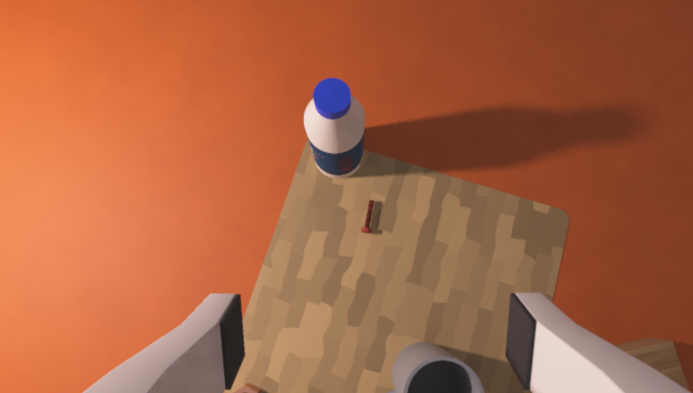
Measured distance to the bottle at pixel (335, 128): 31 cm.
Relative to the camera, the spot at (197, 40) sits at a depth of 45 cm.
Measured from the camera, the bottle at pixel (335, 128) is 31 cm away.
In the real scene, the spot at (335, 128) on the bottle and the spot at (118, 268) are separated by 25 cm, point to point.
